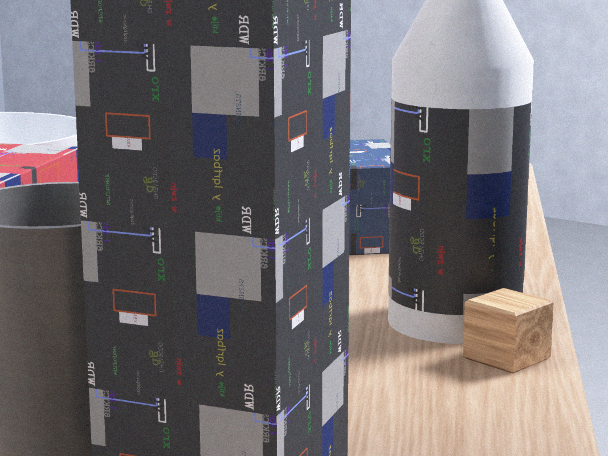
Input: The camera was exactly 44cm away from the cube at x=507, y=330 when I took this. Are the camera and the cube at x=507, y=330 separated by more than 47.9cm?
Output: no
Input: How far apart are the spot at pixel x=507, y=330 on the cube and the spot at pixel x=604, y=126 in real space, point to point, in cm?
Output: 240.6
